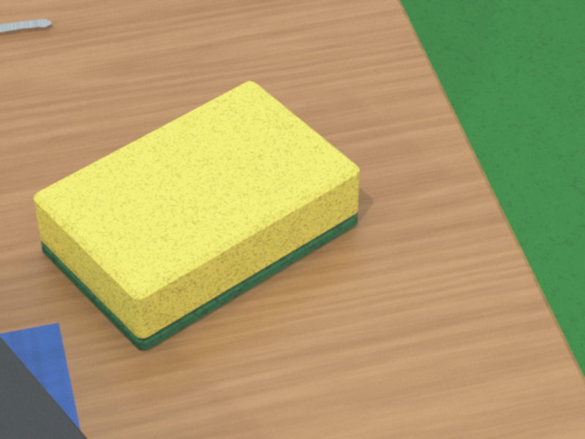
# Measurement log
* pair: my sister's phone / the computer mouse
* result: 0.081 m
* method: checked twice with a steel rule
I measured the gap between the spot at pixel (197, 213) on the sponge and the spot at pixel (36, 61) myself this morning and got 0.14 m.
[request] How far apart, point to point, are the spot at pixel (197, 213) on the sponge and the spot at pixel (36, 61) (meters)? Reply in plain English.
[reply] The direct distance between the spot at pixel (197, 213) on the sponge and the spot at pixel (36, 61) works out to 0.14 metres.
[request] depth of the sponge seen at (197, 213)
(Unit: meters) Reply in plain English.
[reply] The distance between the lens and the sponge seen at (197, 213) is 0.586 metres.
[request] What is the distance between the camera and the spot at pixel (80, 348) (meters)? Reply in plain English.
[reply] The spot at pixel (80, 348) is at a depth of 0.581 metres.
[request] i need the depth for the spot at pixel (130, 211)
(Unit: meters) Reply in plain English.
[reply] Relative to the camera, the spot at pixel (130, 211) sits at a depth of 0.586 metres.
